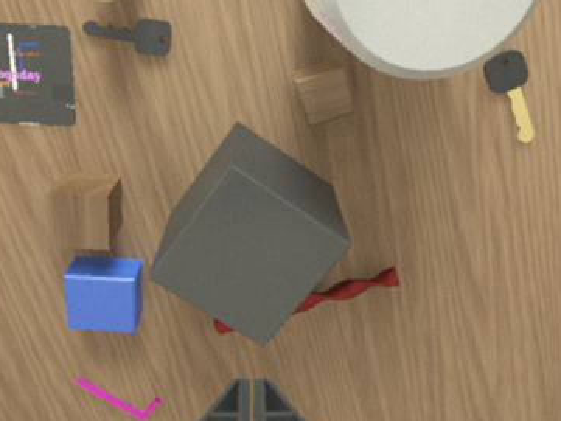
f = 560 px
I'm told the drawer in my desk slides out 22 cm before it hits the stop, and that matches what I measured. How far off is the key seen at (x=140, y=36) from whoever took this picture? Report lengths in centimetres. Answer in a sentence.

Measured from the camera, the key seen at (x=140, y=36) is 27.7 cm away.

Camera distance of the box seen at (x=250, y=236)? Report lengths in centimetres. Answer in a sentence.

Measured from the camera, the box seen at (x=250, y=236) is 25 cm away.

